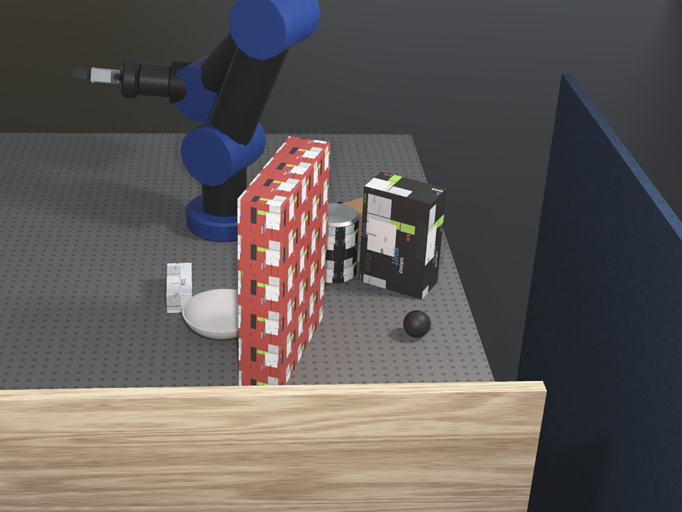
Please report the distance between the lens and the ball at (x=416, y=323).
5 feet

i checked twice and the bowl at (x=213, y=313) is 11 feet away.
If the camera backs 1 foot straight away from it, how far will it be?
12 feet

